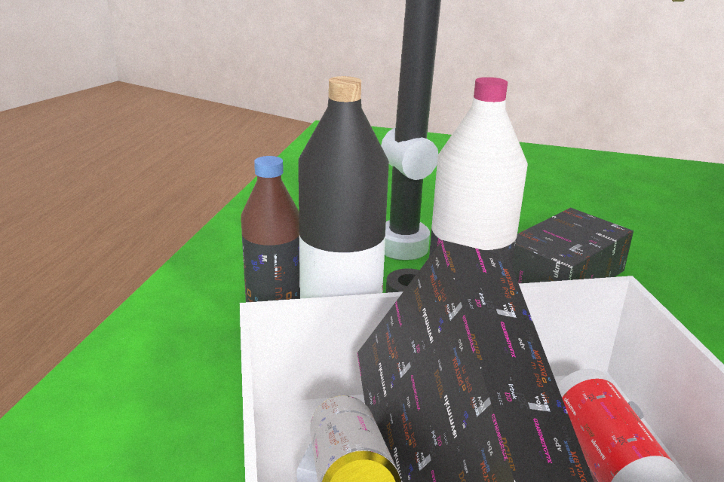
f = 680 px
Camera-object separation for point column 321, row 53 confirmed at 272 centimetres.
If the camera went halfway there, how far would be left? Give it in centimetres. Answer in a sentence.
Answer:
It works out to 136 centimetres.
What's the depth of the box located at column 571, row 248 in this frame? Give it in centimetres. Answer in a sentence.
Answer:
The depth is 65.2 centimetres.
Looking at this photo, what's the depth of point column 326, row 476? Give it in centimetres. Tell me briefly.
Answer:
Depth: 32.2 centimetres.
